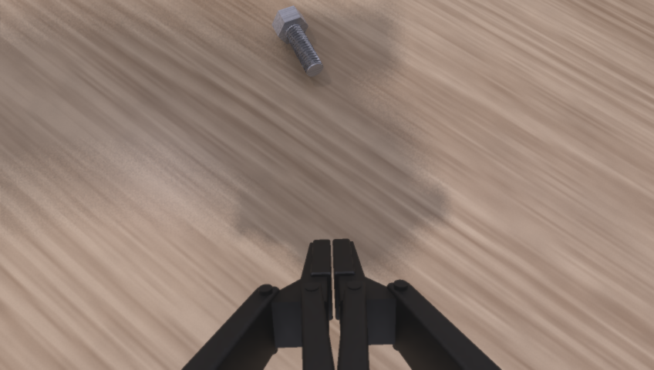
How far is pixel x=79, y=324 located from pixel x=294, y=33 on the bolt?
19.9cm
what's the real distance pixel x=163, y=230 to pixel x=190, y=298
4cm
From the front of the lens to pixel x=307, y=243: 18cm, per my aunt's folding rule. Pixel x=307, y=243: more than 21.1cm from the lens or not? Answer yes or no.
No
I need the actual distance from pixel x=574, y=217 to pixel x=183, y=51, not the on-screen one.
25.7cm
